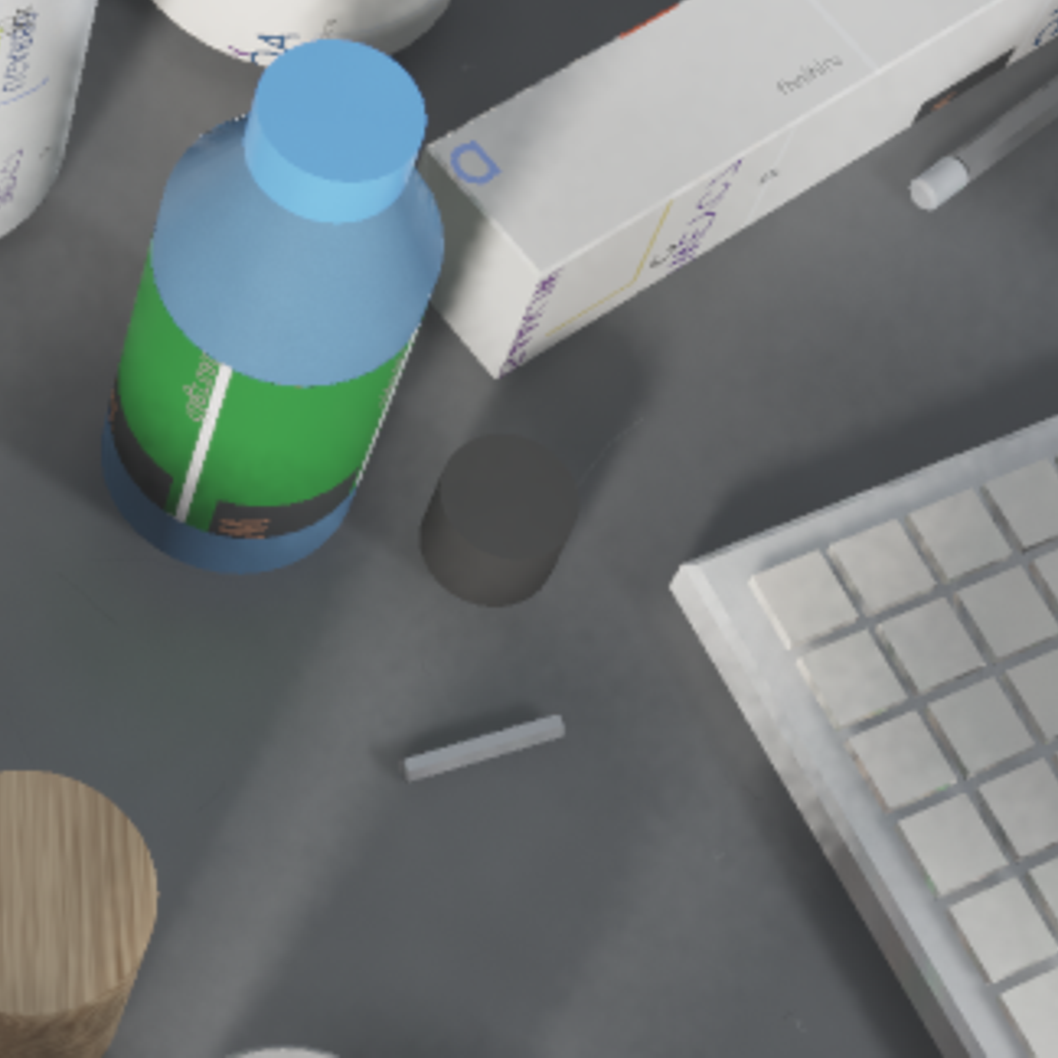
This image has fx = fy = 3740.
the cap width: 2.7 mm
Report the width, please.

Roughly 2.7 cm. The 2.7 mm figure must have the wrong number or unit.

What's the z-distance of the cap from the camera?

73.4 cm

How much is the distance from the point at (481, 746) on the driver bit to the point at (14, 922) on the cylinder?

11.8 cm

